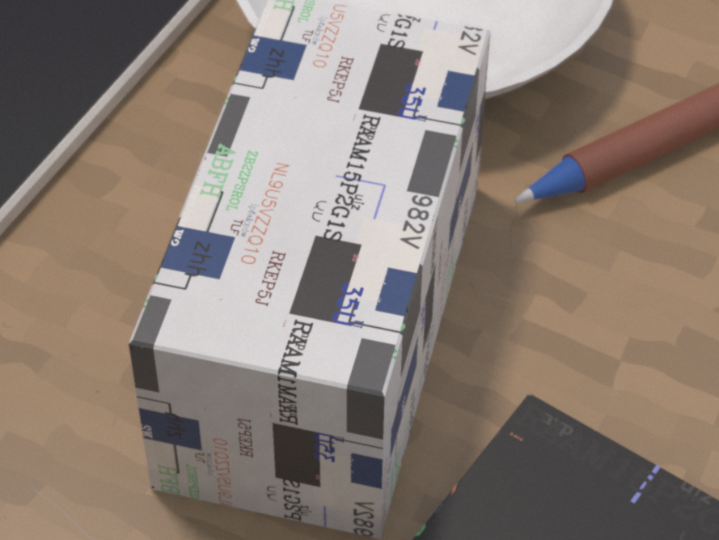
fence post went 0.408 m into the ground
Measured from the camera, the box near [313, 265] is 0.468 m away.
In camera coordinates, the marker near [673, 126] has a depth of 0.574 m.
